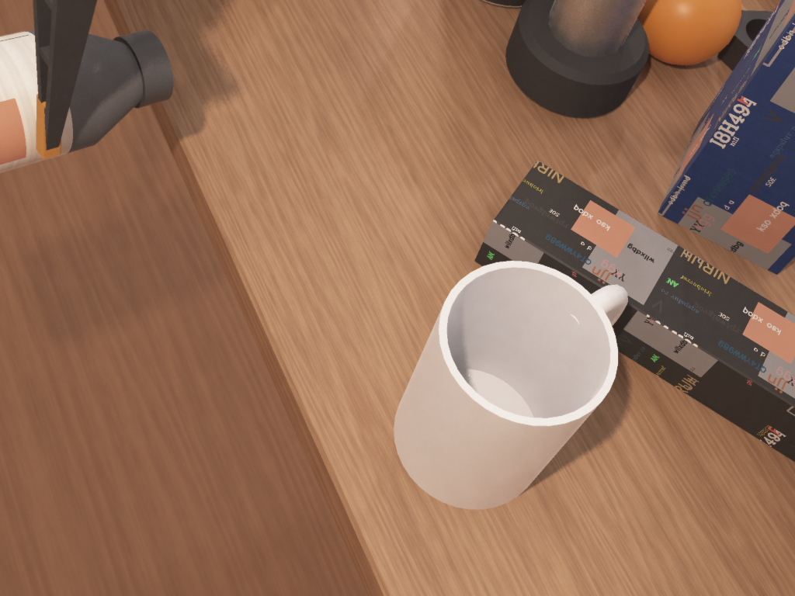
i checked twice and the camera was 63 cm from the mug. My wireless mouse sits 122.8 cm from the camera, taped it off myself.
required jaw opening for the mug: 9.3 cm
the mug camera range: 63 cm
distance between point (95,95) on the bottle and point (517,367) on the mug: 29.6 cm
